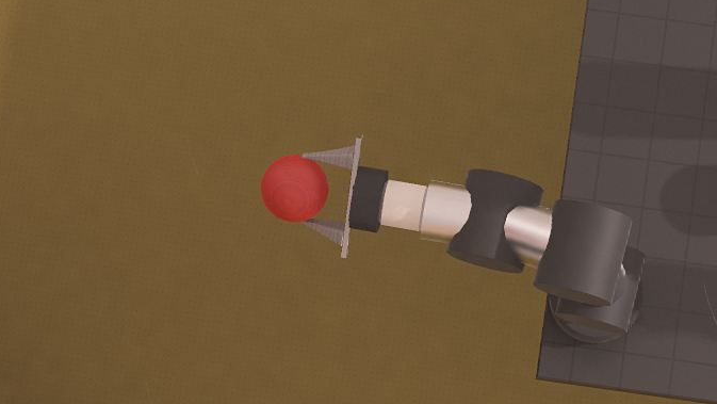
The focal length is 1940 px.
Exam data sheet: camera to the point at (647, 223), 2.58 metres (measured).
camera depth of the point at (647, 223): 2.58 metres
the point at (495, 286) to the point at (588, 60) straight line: 0.77 metres
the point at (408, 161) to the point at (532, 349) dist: 0.39 metres
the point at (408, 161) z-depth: 3.36 metres
